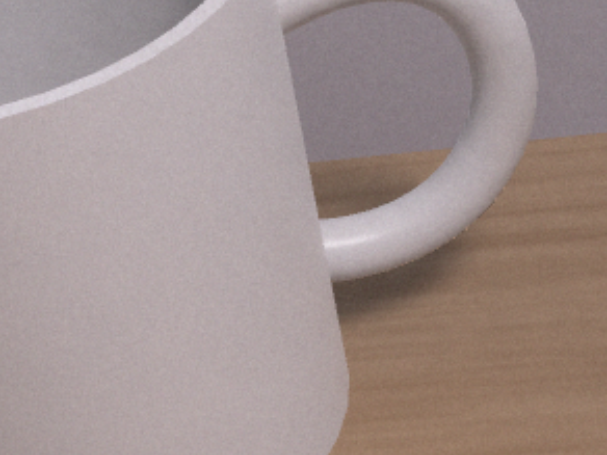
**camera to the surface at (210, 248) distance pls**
27.7 centimetres

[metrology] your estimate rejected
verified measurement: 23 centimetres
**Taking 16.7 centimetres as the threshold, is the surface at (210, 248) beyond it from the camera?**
Yes

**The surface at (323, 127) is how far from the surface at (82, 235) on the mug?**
38.7 centimetres

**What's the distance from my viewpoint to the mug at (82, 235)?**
21.9 centimetres

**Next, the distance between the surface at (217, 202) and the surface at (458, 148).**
4.6 centimetres

